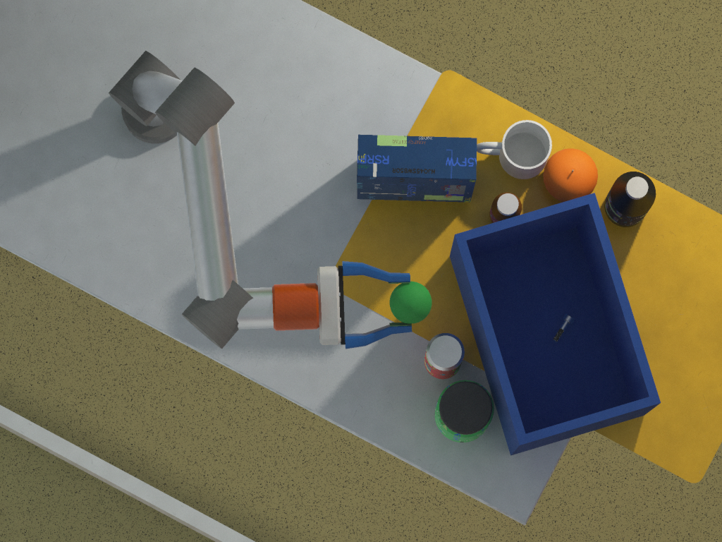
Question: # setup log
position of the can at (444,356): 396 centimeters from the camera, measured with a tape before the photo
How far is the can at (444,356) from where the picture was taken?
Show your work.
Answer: Distance ≈ 396.0 cm (your figure)
Answer: 396.0 cm
